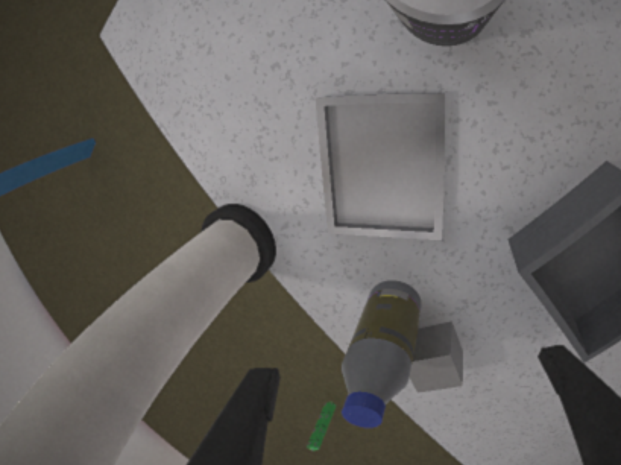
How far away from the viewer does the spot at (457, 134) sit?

Approx. 0.238 meters.

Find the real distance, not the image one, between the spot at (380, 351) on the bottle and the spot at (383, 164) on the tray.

Approx. 0.152 meters.

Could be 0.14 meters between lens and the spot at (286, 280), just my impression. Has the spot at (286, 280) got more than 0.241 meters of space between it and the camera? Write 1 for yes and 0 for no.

1

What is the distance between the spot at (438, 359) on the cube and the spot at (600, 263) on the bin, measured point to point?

Approx. 0.184 meters.

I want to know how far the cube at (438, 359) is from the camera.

Approx. 0.281 meters.

